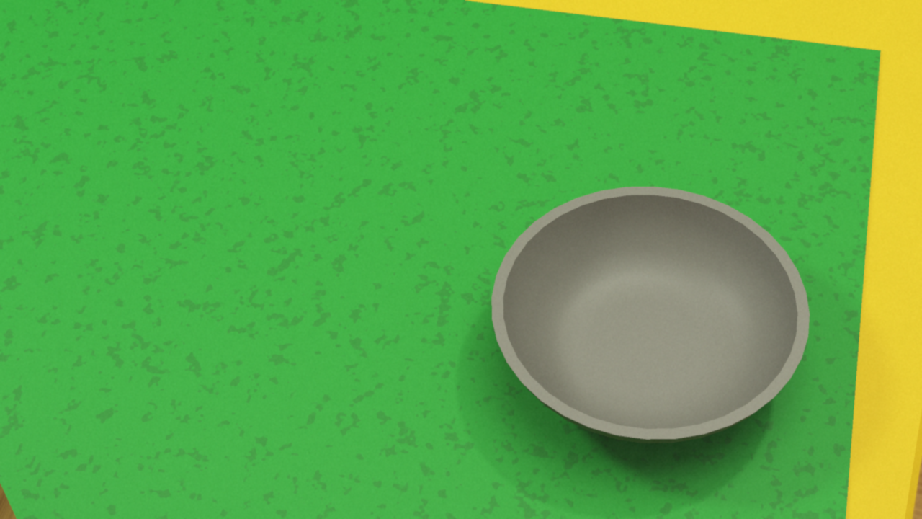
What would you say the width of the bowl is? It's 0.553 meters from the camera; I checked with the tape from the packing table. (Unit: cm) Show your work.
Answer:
Distance from the camera = 55.3 cm (as stated)
Edges: (492, 315), (809, 315)
Size in the image = 809 - 492 = 317 px
Focal length ≈ 1690 px
Actual size = distance from the camera · size in the image / focal length = 55.3 · 317 / 1690 = 10.4 cm
